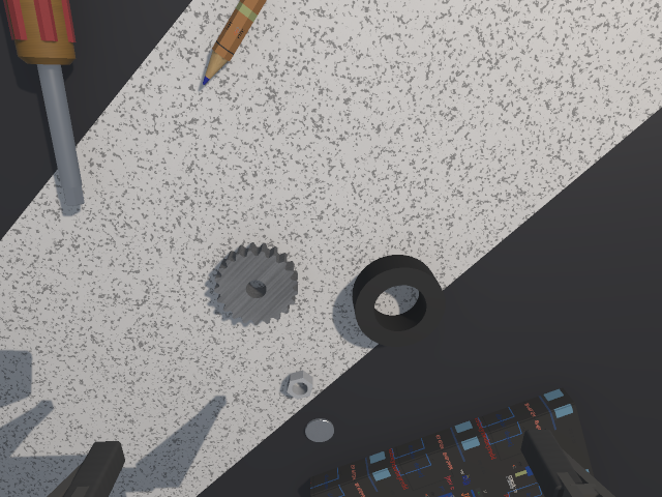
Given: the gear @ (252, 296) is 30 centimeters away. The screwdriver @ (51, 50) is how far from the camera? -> 22.7 centimeters
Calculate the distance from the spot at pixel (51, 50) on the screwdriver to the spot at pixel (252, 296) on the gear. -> 17.6 centimeters
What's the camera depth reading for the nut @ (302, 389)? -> 34.4 centimeters
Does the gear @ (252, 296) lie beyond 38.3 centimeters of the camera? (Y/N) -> N
